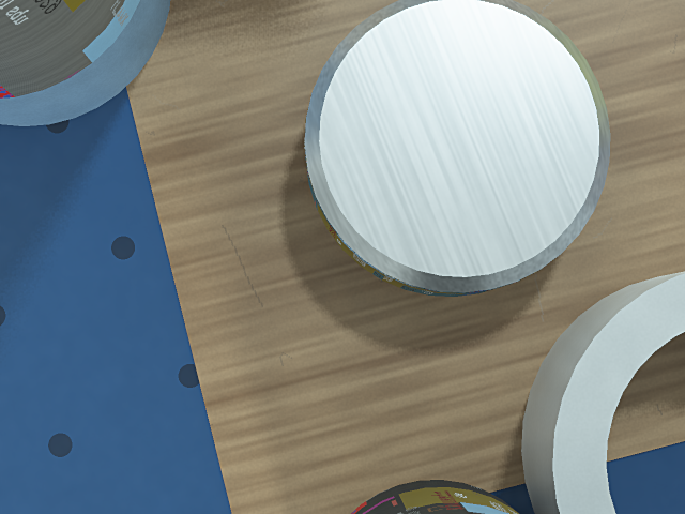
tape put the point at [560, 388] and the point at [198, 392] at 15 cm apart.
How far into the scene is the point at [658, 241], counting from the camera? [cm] That's 50 cm.
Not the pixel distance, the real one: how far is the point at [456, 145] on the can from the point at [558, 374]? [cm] 10 cm
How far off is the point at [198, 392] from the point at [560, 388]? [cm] I get 15 cm.
